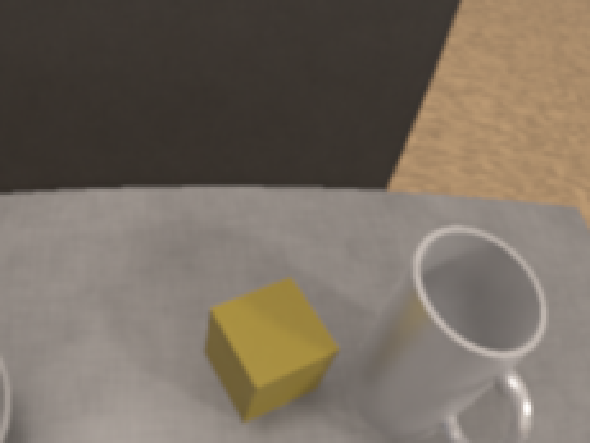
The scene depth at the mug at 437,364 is 247mm.
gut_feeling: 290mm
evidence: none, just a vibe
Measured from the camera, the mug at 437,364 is 247mm away.
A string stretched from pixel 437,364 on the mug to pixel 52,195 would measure 294mm.
